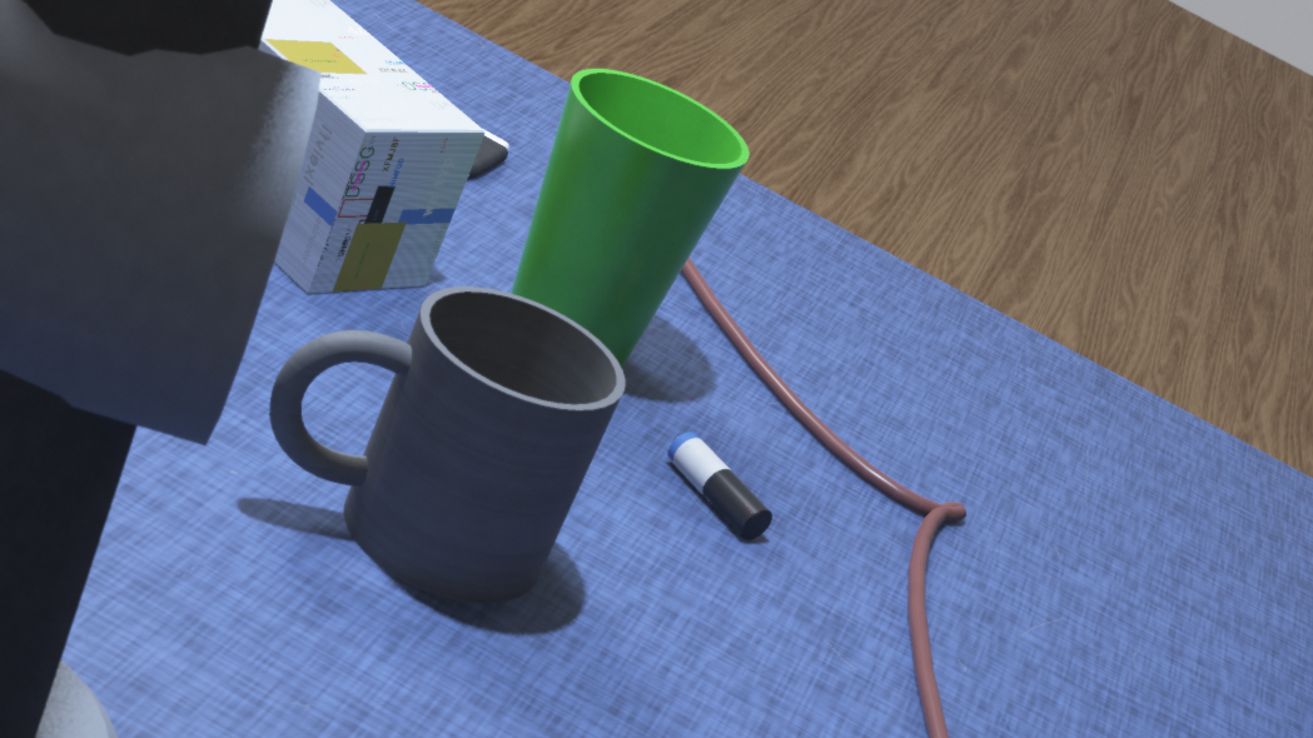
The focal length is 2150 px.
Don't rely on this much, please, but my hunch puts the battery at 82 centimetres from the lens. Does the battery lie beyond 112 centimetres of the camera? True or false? false
